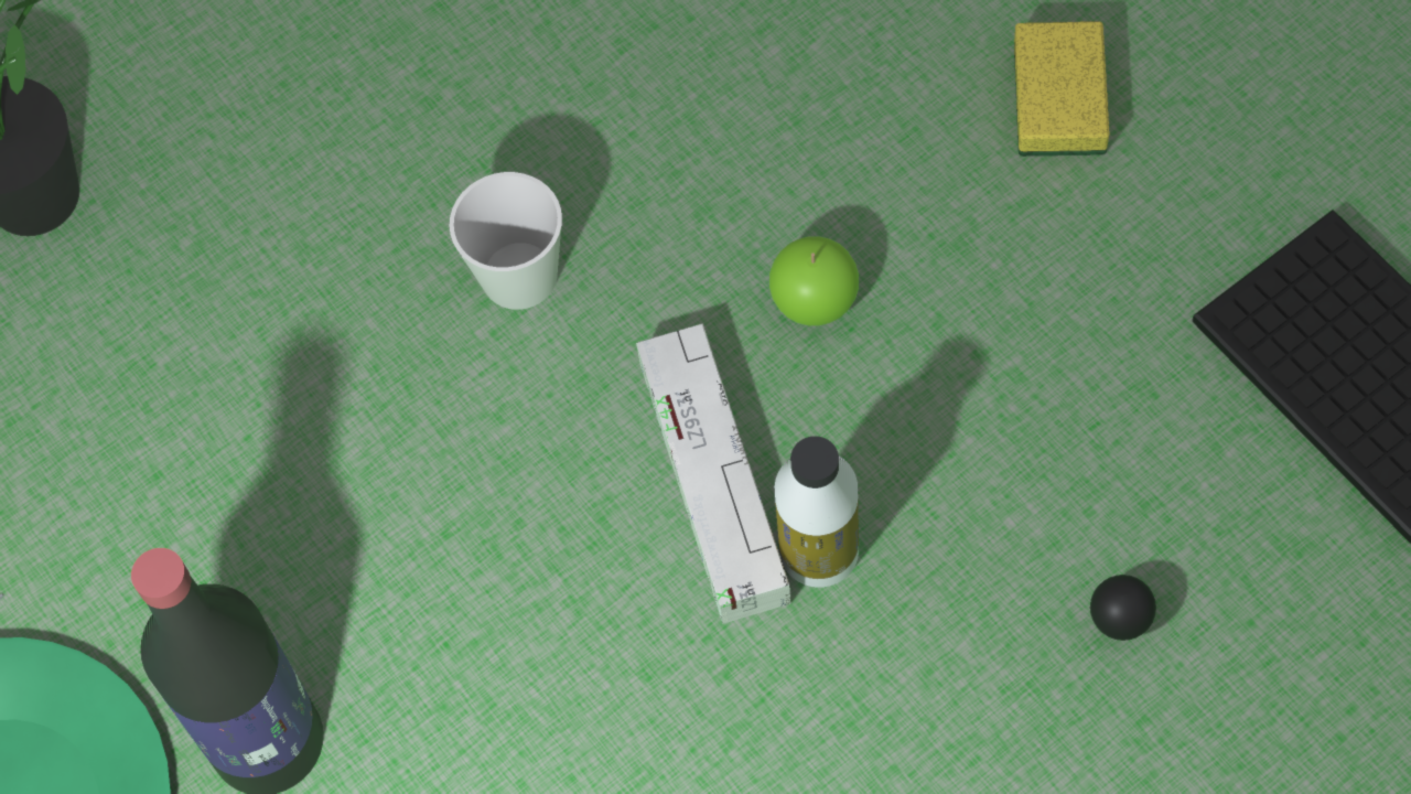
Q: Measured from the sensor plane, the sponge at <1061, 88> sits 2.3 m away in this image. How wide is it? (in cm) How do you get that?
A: Distance = 230.0 cm (from the question)
Edges: (1015, 91), (1106, 87)
Apparent size = √((1106 − 1015)² + (91 − 87)²) = 91 px
Focal length ≈ 2730 px
Actual size = distance × apparent size ÷ focal length = 230.0 × 91 ÷ 2730 = 7.7 cm
